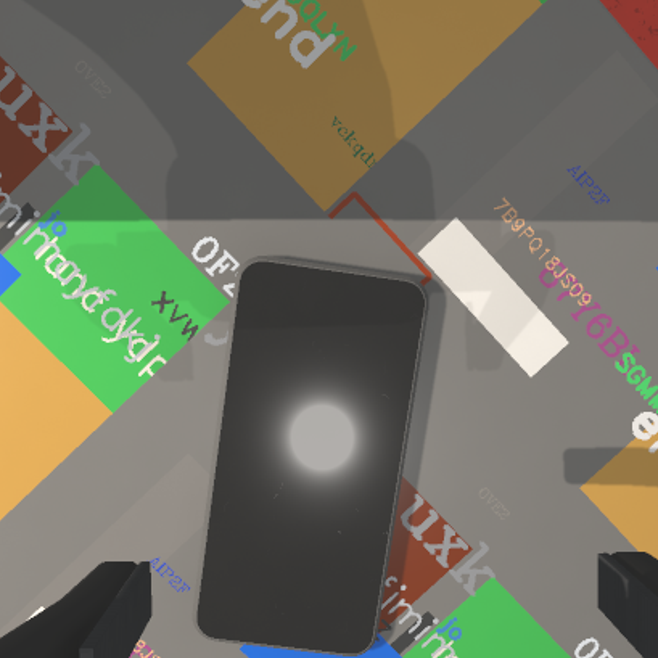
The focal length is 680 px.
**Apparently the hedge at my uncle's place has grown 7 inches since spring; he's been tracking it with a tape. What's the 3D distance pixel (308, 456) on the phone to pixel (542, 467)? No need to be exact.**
4 inches.

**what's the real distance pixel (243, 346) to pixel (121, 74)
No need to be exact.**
4 inches.

